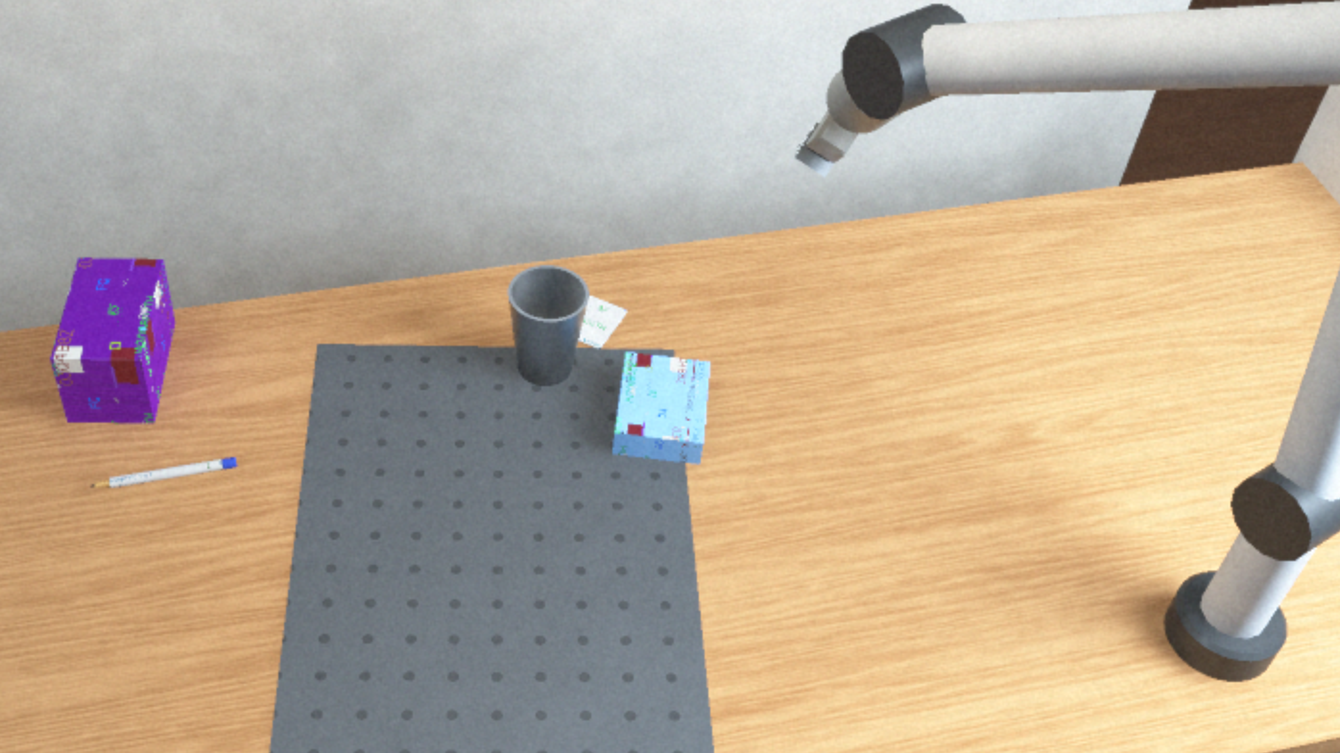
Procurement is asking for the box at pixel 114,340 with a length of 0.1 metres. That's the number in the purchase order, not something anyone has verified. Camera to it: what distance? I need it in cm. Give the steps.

Real span ≈ 13.5 cm
Opposite edges: (110, 422), (114, 257)
Span in pixels = √((114 − 110)² + (422 − 257)²) = 165 px
Focal length ≈ 1580 px
Depth = focal length × real span ÷ span in pixels = 1580 × 13.5 ÷ 165 = 129.3 cm
